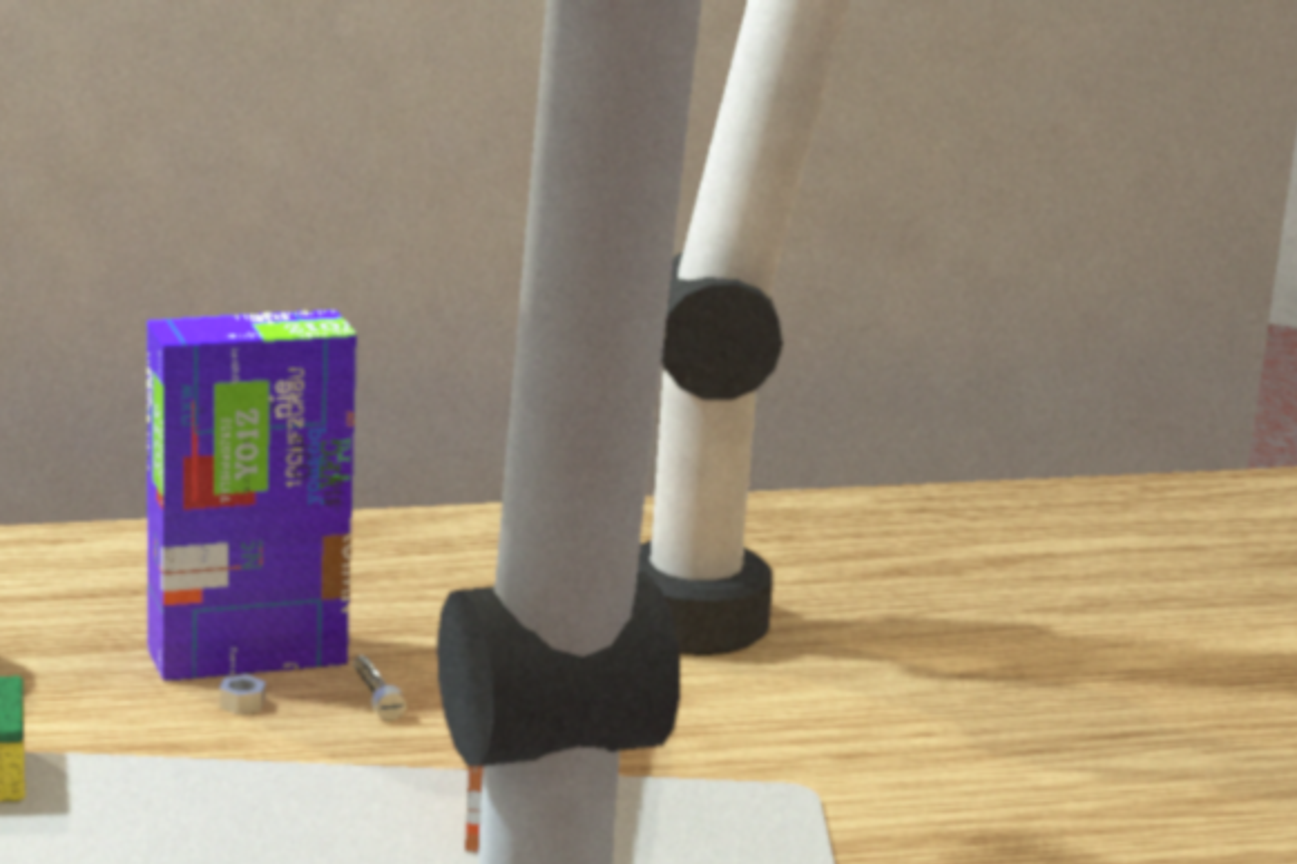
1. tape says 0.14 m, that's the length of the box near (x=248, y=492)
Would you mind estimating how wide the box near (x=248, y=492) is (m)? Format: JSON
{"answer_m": 0.08}
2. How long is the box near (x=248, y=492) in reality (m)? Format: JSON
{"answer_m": 0.14}
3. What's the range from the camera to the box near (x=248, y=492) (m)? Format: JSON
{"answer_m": 1.12}
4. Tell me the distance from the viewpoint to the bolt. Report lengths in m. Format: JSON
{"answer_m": 1.11}
